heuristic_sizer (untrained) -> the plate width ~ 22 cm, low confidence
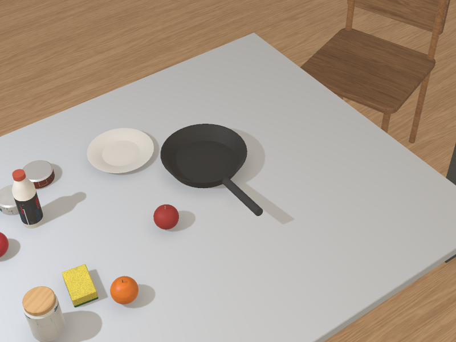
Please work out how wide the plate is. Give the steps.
Distance from the camera ≈ 198.5 cm
Edge pixels: (87, 150), (153, 150)
Span in the image = 153 - 87 = 66 px
Focal length ≈ 700 px
Actual span = distance from the camera · span in the image / focal length = 198.5 · 66 / 700 = 18.7 cm
